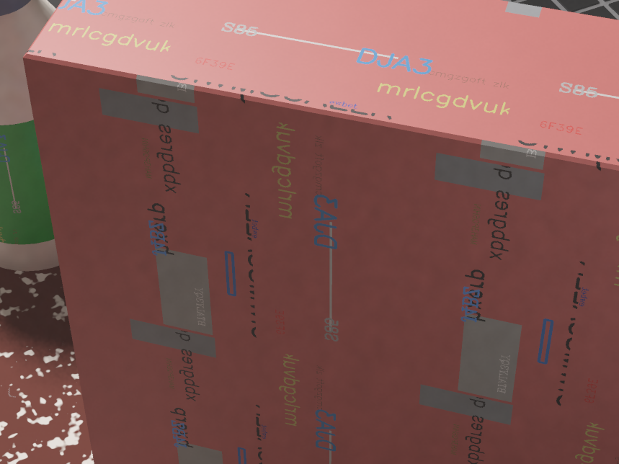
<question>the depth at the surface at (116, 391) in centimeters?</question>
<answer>roughly 45.6 cm</answer>
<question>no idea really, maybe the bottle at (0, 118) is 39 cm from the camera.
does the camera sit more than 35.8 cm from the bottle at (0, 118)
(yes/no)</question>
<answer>yes</answer>
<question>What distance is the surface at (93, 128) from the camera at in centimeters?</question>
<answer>roughly 38.2 cm</answer>
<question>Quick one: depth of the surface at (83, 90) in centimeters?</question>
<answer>roughly 37.3 cm</answer>
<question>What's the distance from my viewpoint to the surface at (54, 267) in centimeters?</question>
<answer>roughly 60.9 cm</answer>
